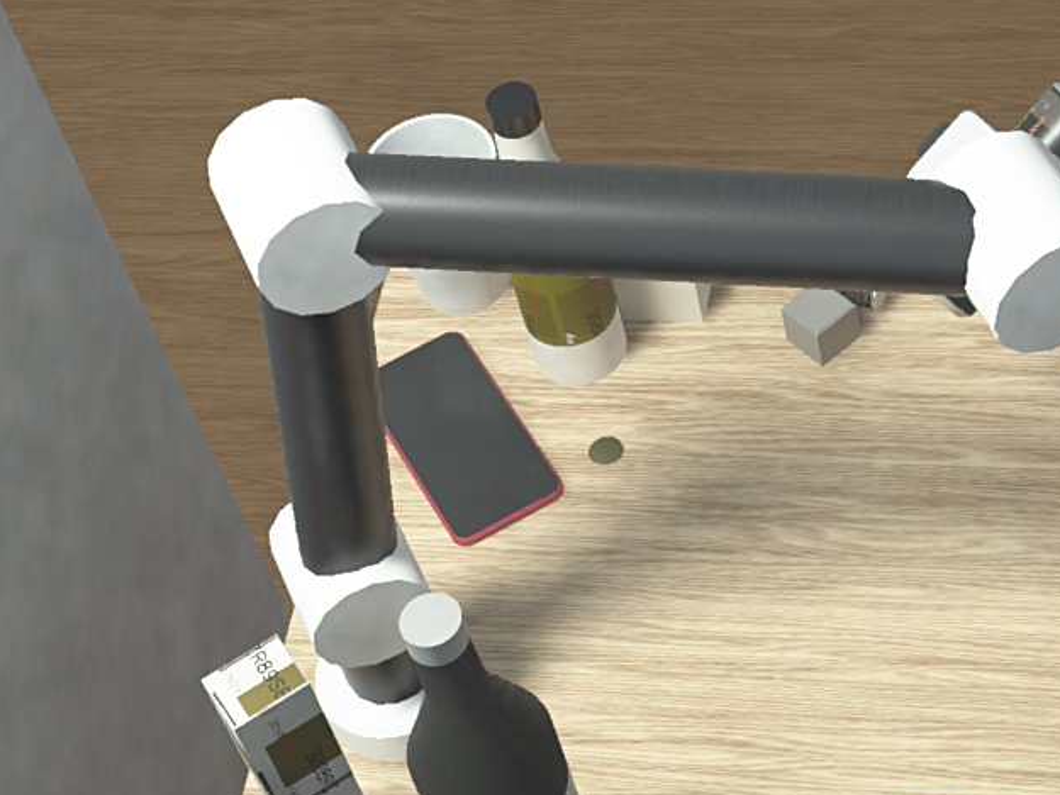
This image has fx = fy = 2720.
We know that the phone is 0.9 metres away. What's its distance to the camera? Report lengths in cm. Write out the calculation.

Depth ≈ 90.0 cm, as given
So the depth is 90.0 cm.
